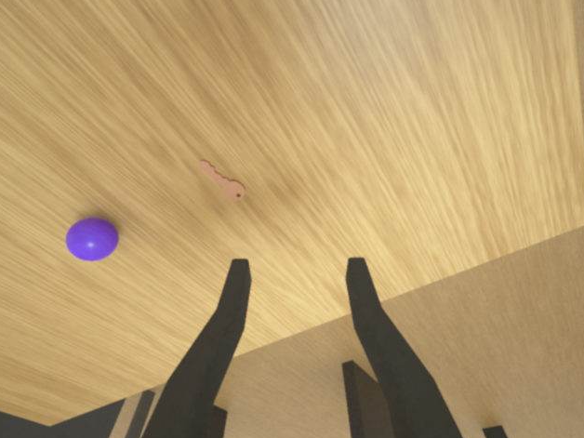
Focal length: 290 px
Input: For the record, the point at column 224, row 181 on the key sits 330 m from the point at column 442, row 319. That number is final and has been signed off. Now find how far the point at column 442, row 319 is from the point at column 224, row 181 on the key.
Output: That 330 m doesn't fit this picture. I'd estimate 1.626 m.
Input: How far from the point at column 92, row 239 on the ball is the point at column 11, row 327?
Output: ~0.279 m
